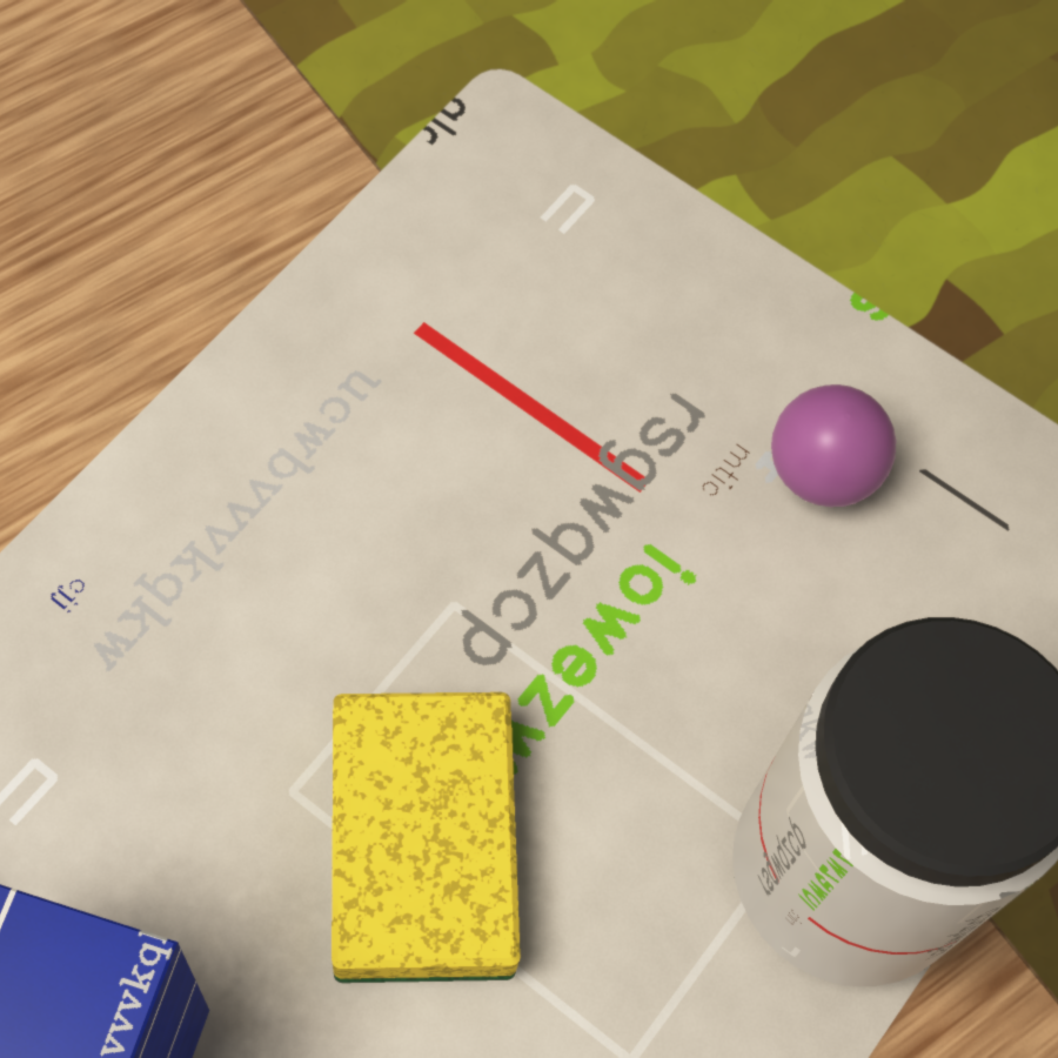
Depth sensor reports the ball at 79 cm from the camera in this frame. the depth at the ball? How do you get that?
Distance from the camera = 79.0 cm (your figure)
There's nothing to calculate: the depth is 79.0 cm.
